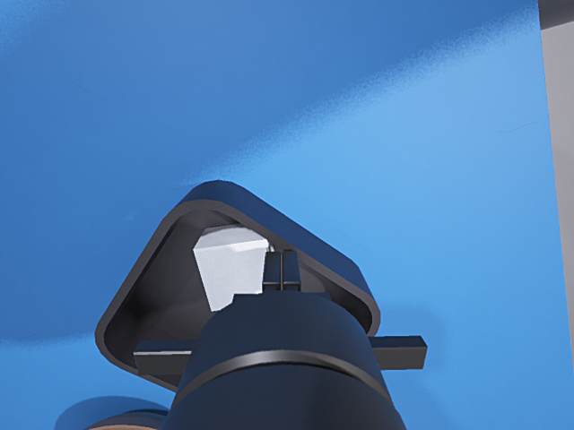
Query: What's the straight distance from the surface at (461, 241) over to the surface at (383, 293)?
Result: 6.2 centimeters.
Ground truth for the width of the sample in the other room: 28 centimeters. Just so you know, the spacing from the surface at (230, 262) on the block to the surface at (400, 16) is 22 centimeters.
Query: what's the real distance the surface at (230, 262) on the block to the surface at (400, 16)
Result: 22 centimeters.
